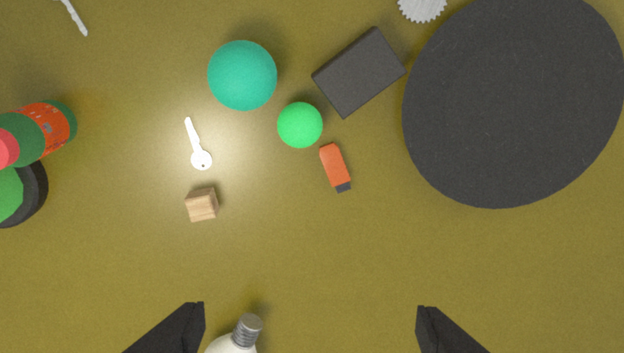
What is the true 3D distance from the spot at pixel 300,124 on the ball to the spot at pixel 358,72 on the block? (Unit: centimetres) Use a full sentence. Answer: From the spot at pixel 300,124 on the ball to the spot at pixel 358,72 on the block it is 6.5 cm.
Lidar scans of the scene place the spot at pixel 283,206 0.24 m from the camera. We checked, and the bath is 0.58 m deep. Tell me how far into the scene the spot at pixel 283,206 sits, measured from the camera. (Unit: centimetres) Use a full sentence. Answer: The distance between the lens and the spot at pixel 283,206 is 24 cm.
